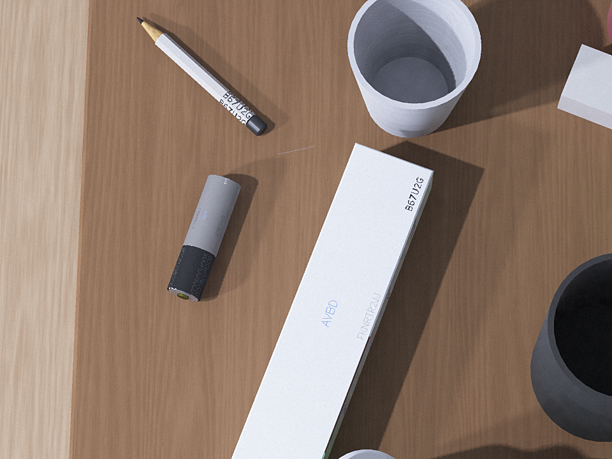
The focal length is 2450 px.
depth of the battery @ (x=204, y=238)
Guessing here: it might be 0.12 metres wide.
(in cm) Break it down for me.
Physical size: about 1.8 cm
Endpoints: (187, 232), (220, 243)
Apparent size = sqrt((220 - 187)^2 + (243 - 232)^2) = 35 px
Depth = focal length * physical size / apparent size = 2450 * 1.8 / 35 = 126.0 cm
